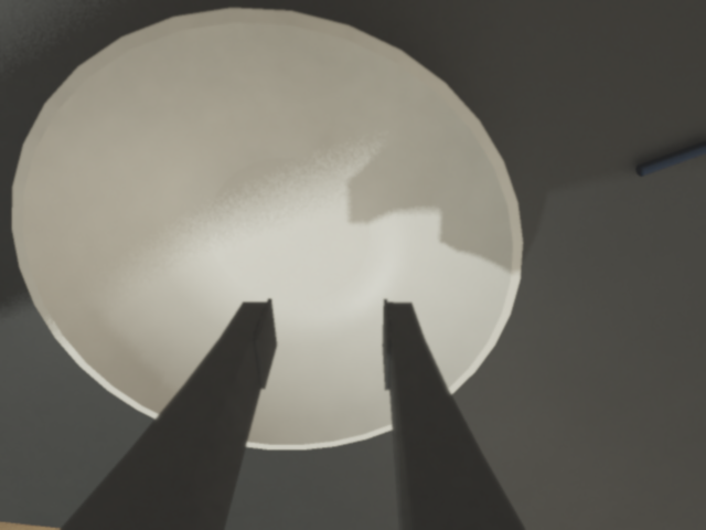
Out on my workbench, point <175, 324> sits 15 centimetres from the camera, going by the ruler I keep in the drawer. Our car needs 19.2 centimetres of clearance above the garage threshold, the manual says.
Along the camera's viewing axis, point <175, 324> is 15 centimetres out.
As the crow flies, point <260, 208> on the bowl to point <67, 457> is 17 centimetres.
